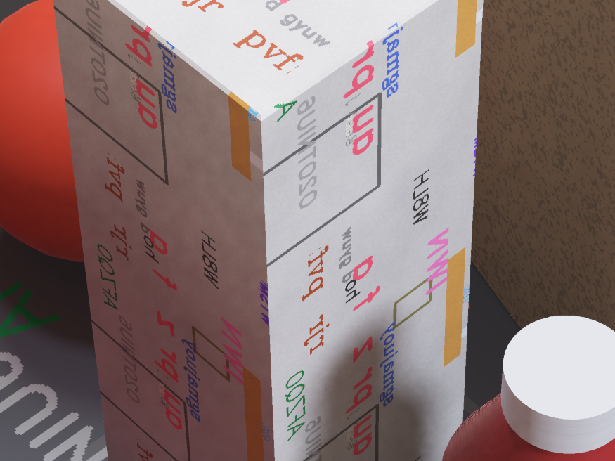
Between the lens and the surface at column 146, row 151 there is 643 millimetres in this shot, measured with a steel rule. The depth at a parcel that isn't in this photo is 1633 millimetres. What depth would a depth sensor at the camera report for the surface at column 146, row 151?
643 millimetres
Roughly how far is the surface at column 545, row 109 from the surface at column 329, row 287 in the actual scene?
109 millimetres
